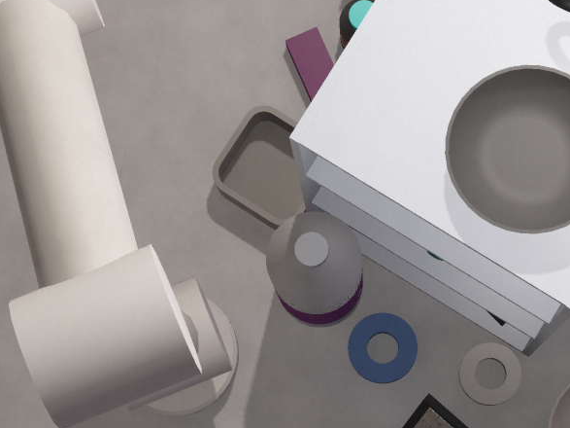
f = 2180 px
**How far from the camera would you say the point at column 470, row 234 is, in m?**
1.7

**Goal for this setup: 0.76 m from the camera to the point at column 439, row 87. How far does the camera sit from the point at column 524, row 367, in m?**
2.21

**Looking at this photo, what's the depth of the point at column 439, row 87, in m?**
1.72

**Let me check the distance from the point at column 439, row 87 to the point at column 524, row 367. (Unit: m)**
0.56

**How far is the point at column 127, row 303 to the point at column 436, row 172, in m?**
0.34

